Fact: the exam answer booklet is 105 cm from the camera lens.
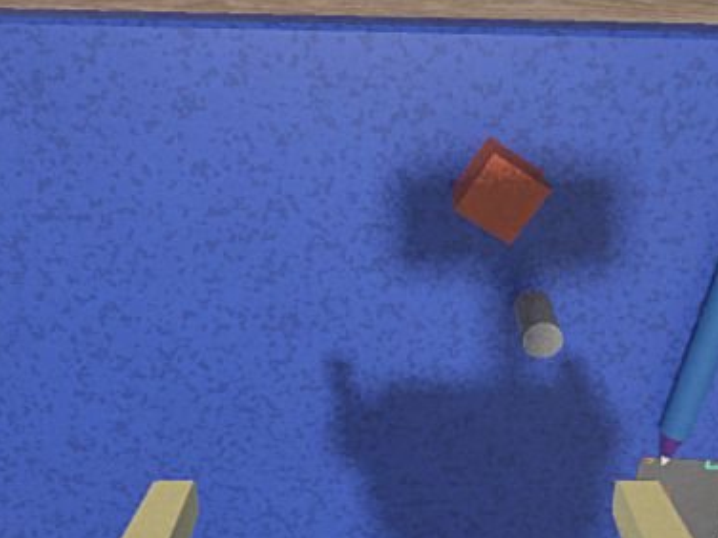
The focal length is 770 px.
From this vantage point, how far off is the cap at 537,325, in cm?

About 26.1cm.

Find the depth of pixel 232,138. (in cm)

Depth: 27.1cm.

